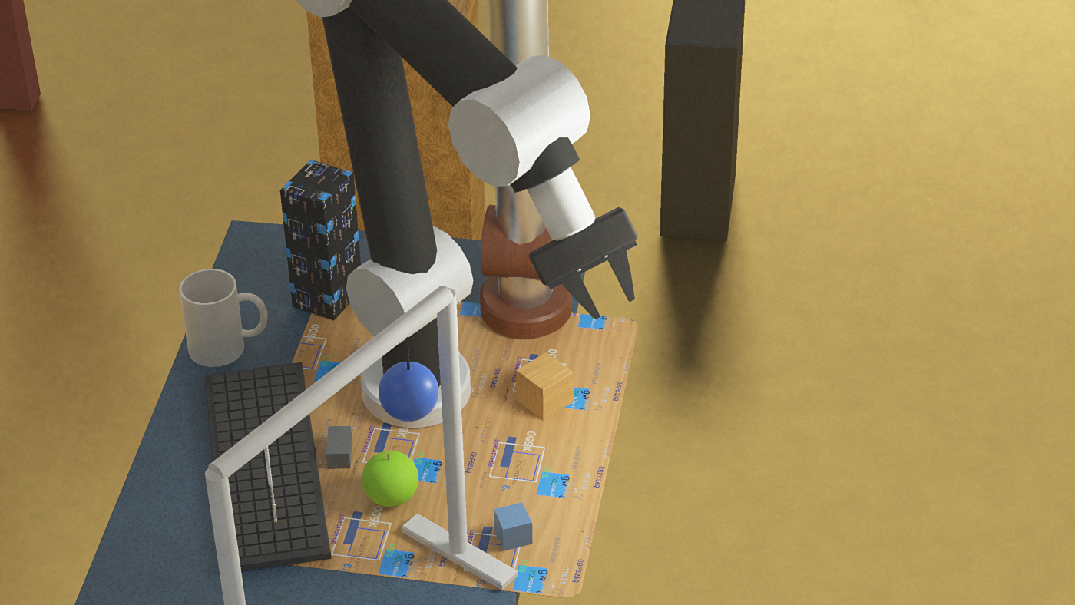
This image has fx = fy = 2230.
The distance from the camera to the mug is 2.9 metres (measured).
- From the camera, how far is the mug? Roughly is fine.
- 2.9 metres.
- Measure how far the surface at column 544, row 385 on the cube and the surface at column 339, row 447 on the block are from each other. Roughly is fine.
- 0.3 metres.
